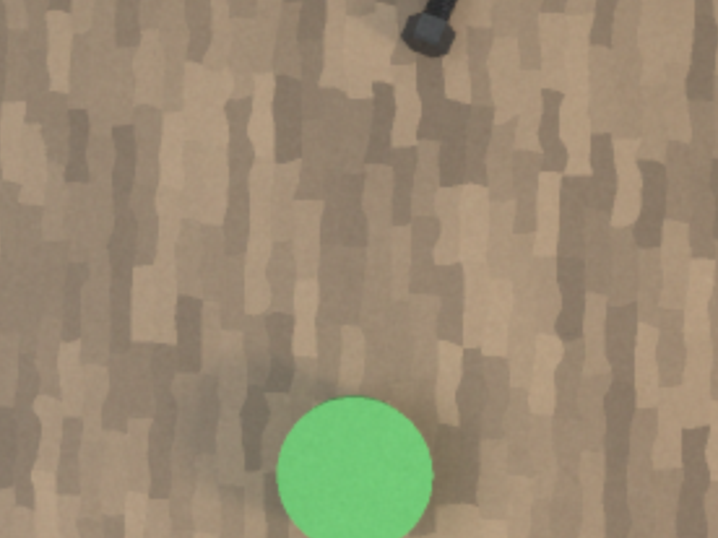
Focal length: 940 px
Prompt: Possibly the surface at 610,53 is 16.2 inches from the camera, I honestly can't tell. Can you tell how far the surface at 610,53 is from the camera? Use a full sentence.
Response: The distance between the lens and the surface at 610,53 is 13.9 inches.

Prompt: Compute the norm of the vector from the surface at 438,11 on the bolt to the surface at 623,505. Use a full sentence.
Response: In the real scene, the surface at 438,11 on the bolt and the surface at 623,505 are separated by 7.3 inches, point to point.

